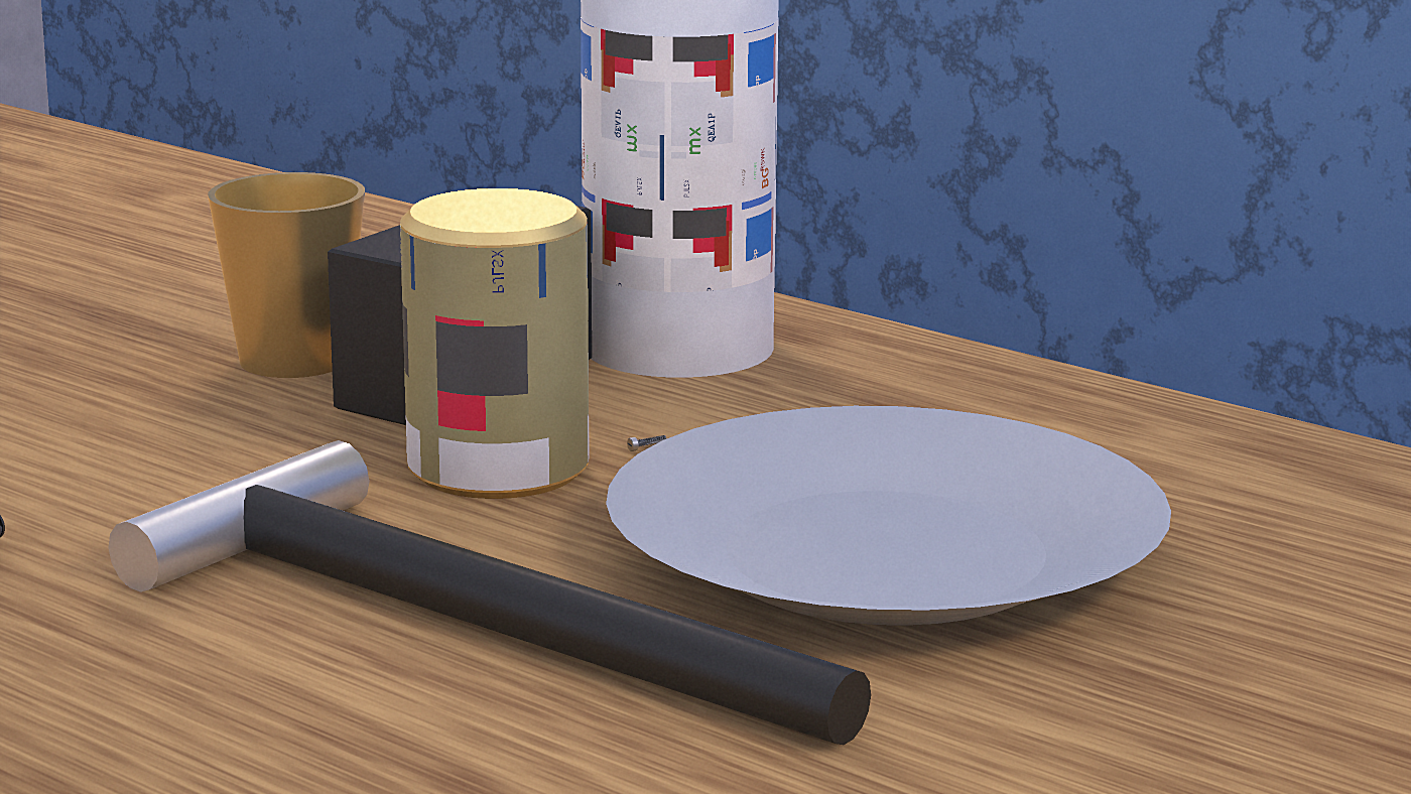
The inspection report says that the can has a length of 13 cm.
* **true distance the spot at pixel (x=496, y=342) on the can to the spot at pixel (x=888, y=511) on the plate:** 17 cm
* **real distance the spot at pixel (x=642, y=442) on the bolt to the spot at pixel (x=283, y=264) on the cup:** 19 cm
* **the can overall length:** 13 cm
